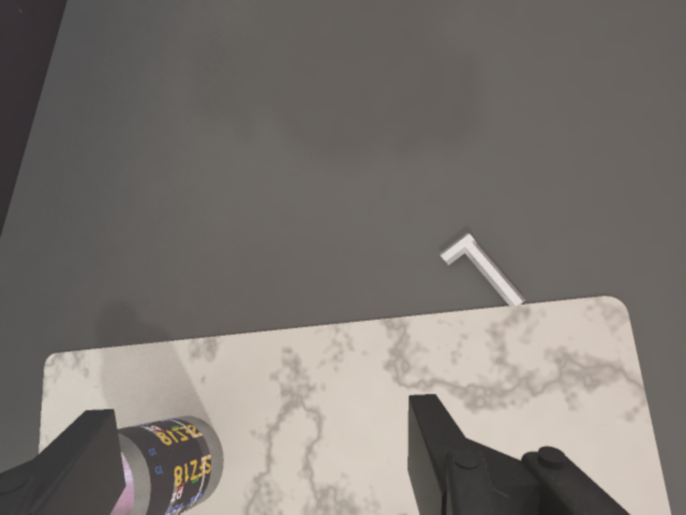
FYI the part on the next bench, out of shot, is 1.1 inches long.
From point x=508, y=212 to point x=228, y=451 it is 9 inches.
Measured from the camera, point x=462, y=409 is 10.6 inches away.
